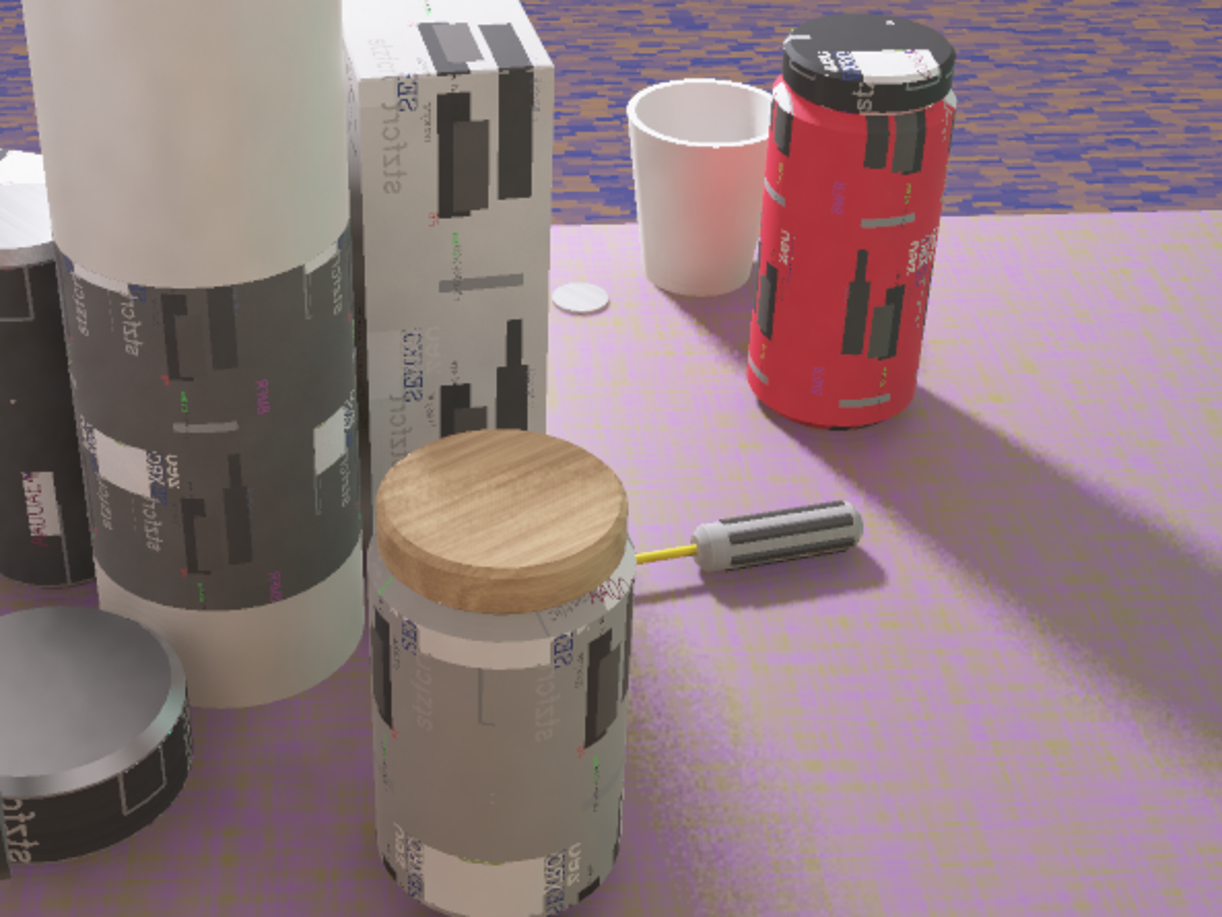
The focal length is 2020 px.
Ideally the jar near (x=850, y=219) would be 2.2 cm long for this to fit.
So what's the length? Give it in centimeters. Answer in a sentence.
The true length of the jar near (x=850, y=219), not its pixel size, is 15.6 cm.
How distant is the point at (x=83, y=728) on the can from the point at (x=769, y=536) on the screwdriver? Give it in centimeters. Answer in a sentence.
The 3D distance between the point at (x=769, y=536) on the screwdriver and the point at (x=83, y=728) on the can comes to 24.9 cm.
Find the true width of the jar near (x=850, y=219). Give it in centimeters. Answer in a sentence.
The width of the jar near (x=850, y=219) is 6.4 cm.
